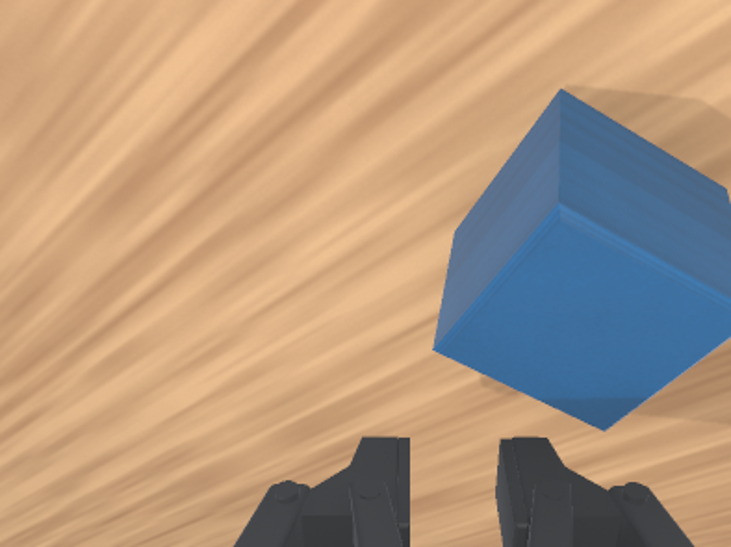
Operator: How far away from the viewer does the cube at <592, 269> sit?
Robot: 104 mm.
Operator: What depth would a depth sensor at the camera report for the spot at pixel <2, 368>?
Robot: 220 mm.
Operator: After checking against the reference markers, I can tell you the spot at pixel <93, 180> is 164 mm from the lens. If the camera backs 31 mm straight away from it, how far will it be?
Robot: 195 mm.
